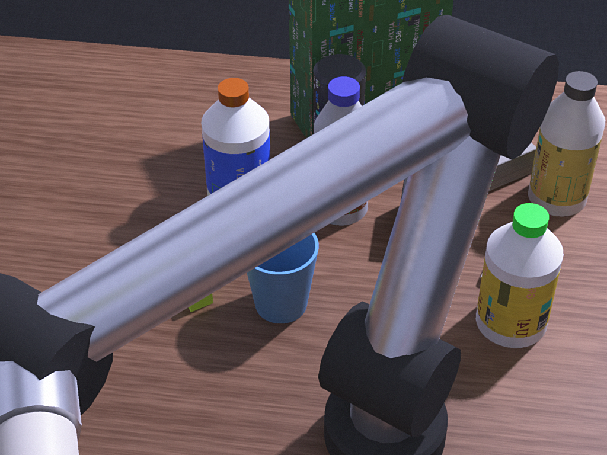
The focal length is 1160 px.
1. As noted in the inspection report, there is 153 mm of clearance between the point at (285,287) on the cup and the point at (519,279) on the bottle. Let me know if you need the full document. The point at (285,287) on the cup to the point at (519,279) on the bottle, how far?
153 mm
